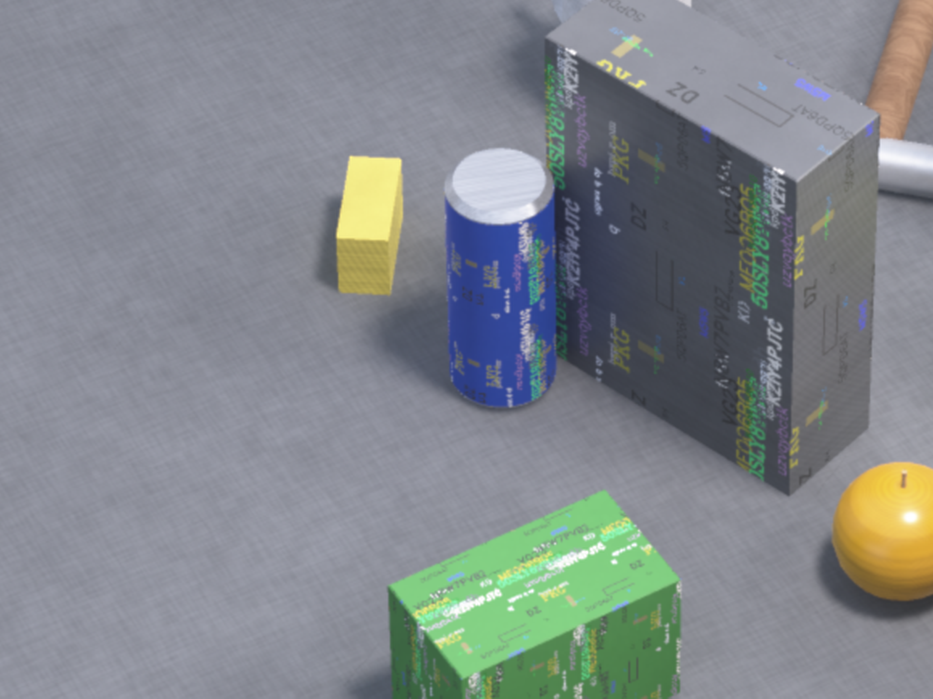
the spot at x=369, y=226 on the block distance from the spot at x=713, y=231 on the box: 0.24m
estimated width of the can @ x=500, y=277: 0.05m
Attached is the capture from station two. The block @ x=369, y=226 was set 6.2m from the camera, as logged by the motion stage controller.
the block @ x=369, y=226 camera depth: 6.2m
